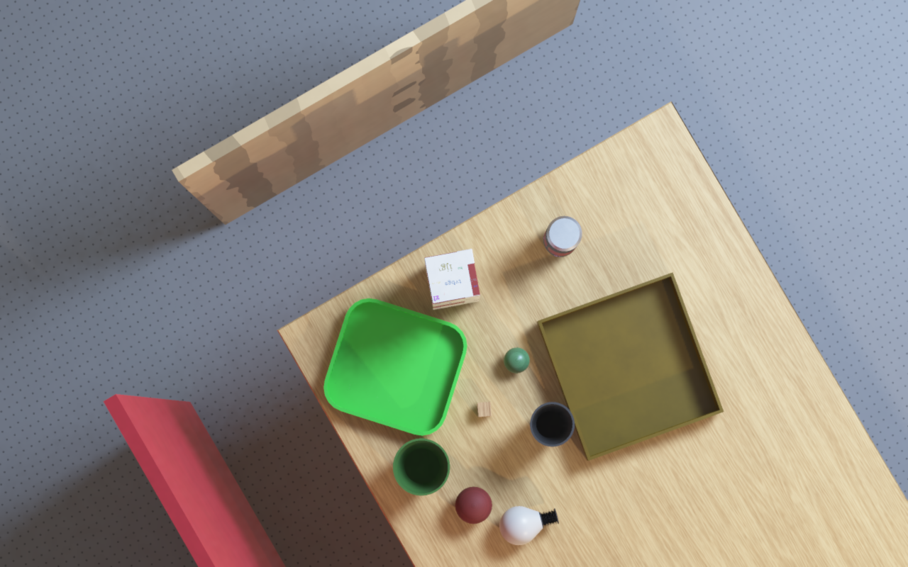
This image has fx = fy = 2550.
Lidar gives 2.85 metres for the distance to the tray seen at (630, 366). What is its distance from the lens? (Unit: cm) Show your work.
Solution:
Depth = 285.0 cm (as stated)
No estimate is needed, so the answer is 285.0 cm.
